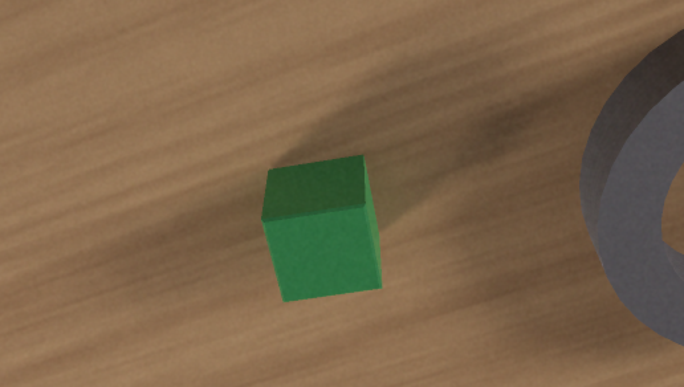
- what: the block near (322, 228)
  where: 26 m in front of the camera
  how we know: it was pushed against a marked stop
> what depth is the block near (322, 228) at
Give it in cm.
It looks closer to 26.5 centimeters, so I'd double-check that 26 m.
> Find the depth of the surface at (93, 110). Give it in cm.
roughly 27.9 centimeters
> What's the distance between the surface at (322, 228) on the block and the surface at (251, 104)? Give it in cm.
roughly 4.5 centimeters
